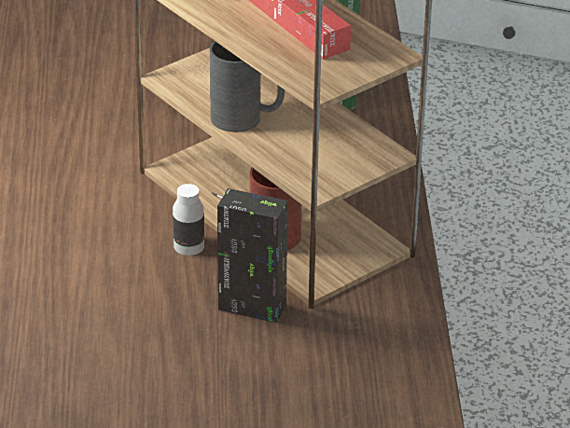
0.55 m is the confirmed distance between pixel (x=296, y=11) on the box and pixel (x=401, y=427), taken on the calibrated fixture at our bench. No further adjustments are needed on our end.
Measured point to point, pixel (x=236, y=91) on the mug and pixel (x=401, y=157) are 0.24 m apart.
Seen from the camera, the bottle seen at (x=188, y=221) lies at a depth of 2.69 m.
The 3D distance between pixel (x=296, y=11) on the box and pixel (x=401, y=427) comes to 0.55 m.
